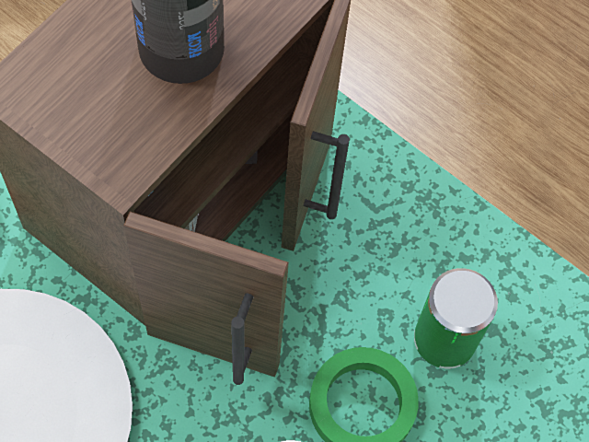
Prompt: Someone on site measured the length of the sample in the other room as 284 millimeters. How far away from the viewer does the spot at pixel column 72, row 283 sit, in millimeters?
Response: around 1282 millimeters

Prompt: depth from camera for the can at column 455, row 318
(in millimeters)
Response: around 1153 millimeters

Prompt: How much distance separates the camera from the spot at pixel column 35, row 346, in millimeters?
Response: around 1247 millimeters

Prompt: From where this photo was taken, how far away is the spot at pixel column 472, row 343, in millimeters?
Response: around 1188 millimeters

